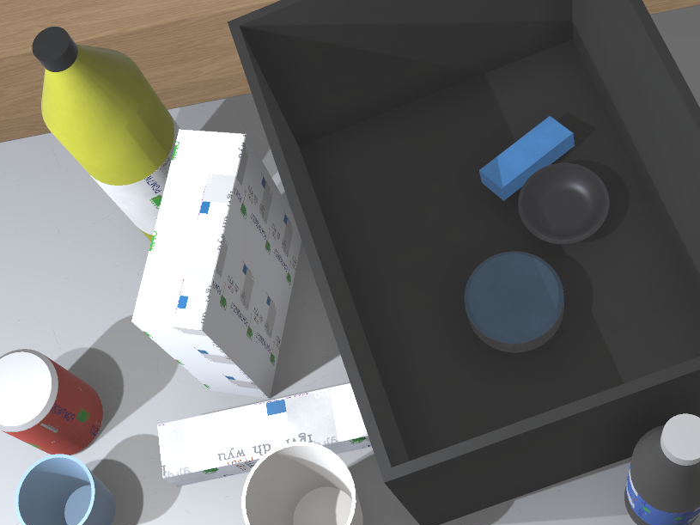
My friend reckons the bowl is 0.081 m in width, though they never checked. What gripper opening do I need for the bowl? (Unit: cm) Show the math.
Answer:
Distance from the camera ~ 101.8 cm
Endpoints: (518, 203), (608, 203)
Apparent span = 608 - 518 = 90 px
Focal length ~ 1130 px
True span = distance from the camera * apparent span / focal length = 101.8 * 90 / 1130 = 8.1 cm
